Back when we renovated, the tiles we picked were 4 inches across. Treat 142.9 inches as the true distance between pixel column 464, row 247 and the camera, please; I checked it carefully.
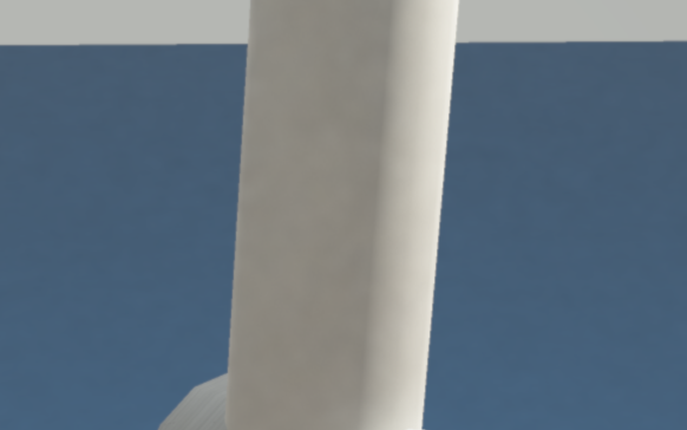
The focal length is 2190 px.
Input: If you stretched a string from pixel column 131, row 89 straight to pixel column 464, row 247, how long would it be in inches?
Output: 48.6 inches.
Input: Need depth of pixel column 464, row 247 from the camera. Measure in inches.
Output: 142.9 inches.
